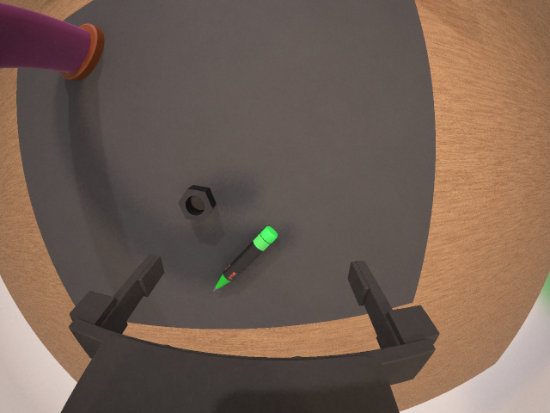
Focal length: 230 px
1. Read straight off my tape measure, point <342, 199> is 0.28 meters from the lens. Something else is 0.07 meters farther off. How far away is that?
0.35 meters
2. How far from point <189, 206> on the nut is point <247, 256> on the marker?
approximately 0.1 meters
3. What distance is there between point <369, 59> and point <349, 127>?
approximately 0.09 meters
